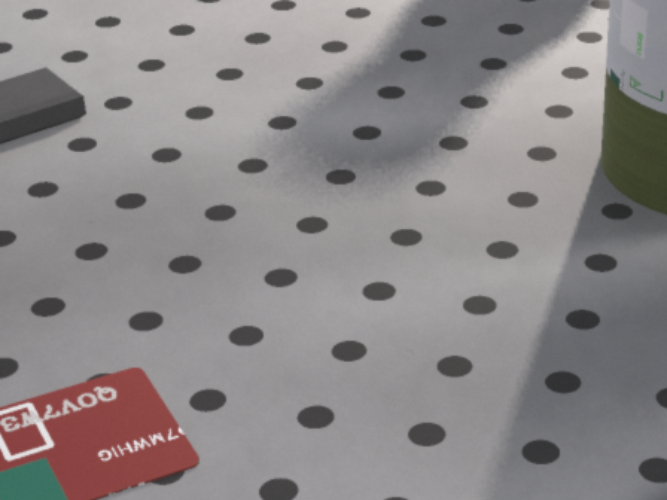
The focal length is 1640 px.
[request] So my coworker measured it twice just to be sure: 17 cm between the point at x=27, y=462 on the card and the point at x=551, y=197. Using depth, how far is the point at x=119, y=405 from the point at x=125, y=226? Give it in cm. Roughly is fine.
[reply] 8 cm
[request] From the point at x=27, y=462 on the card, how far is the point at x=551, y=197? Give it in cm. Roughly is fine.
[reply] 17 cm
